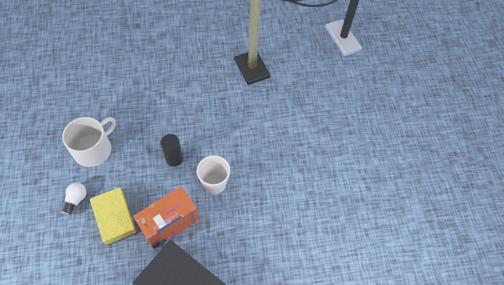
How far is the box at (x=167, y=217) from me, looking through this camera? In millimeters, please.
Depth: 947 mm.
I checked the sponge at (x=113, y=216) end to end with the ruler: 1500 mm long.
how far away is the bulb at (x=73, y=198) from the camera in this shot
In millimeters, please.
Roughly 1004 mm from the viewpoint.
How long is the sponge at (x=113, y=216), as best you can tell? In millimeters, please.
About 111 mm, going by the photo. Is 1500 mm a typo?
